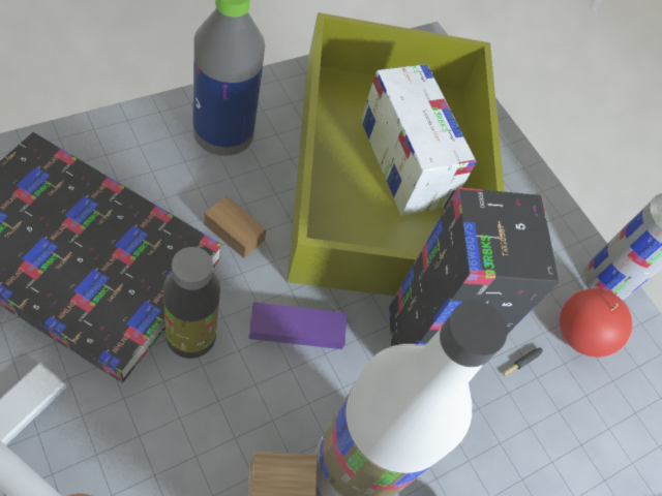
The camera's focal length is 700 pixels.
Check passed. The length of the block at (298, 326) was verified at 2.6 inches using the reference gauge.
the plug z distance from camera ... 20.1 inches
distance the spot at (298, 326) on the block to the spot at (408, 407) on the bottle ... 7.4 inches
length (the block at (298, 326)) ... 2.6 inches
